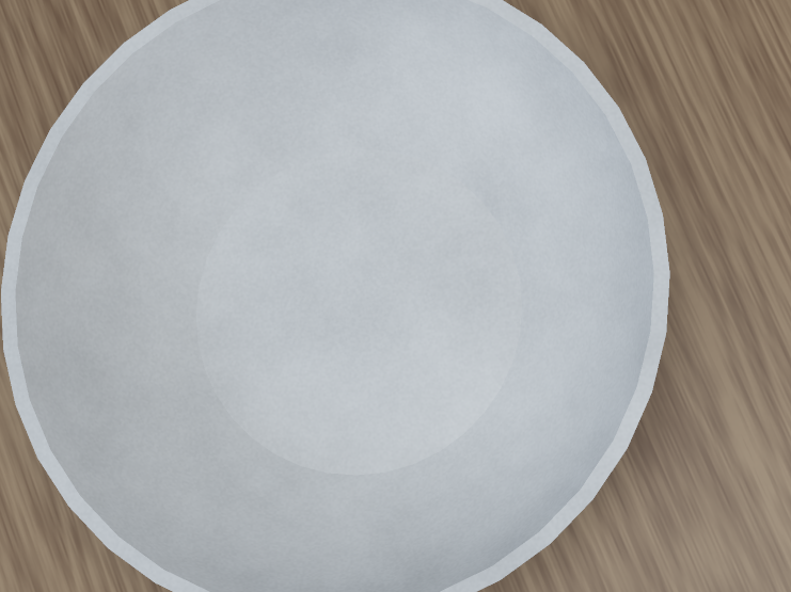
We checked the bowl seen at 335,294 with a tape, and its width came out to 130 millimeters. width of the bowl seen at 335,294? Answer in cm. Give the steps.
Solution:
Physical size = 13.0 cm (as stated)
No estimate is needed, so the answer is 13.0 cm.
